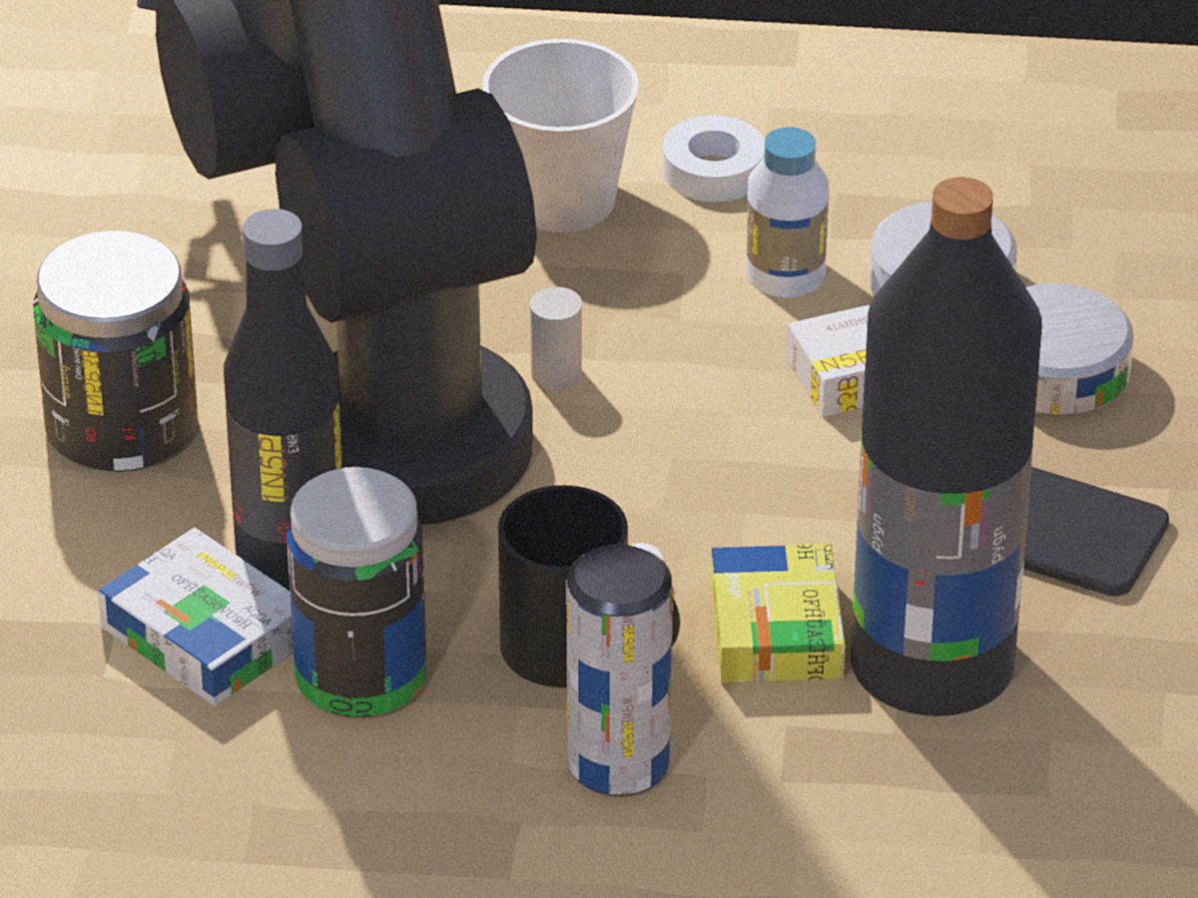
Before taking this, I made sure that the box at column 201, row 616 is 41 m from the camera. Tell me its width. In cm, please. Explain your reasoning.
41 m can't be right, so I'll go by the picture.
Distance ≈ 247.5 cm
Edges: (135, 567), (275, 664)
Size in the image = sqrt((275 - 135)^2 + (664 - 567)^2) = 170 px
Focal length ≈ 4640 px
True size = distance * size in the image / focal length = 247.5 * 170 / 4640 = 9.1 cm
